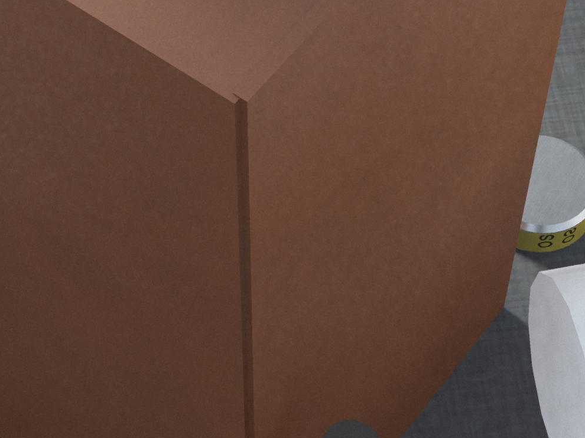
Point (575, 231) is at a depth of 1.39 meters.
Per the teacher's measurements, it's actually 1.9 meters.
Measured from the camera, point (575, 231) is 1.9 meters away.
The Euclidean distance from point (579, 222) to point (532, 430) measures 0.22 meters.
